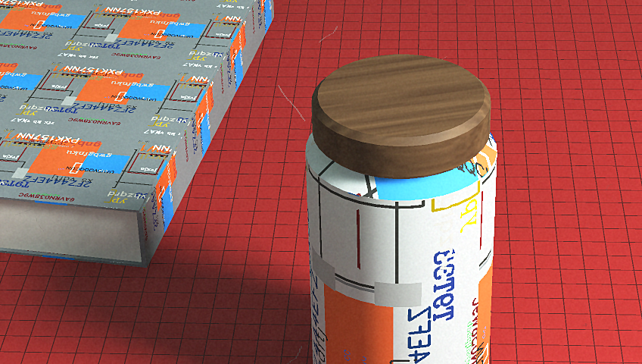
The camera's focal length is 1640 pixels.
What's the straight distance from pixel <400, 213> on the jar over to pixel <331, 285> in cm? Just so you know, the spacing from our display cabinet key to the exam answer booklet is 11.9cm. 4.3
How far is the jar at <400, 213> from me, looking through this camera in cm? 50.5
